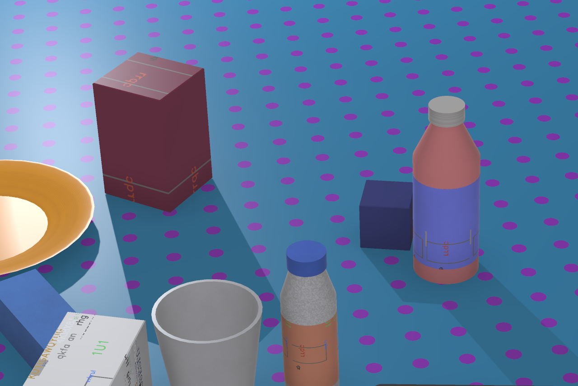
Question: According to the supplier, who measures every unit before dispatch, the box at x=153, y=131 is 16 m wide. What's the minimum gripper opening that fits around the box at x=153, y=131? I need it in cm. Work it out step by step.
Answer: 16 m can't be right, so I'll go by the picture.
Distance from the camera ≈ 159.9 cm
Edge pixels: (98, 136), (208, 128)
Size in the image = √((208 - 98)² + (136 - 128)²) = 110 px
Focal length ≈ 1730 px
True size = distance from the camera · size in the image / focal length = 159.9 · 110 / 1730 = 10.2 cm
